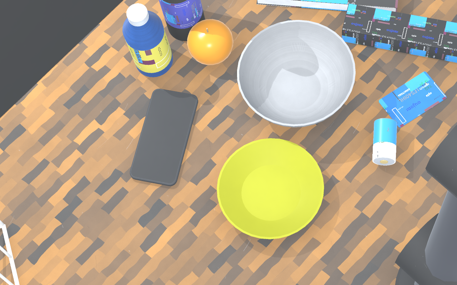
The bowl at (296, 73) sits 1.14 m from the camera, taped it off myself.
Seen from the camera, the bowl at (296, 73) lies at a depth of 1.14 m.
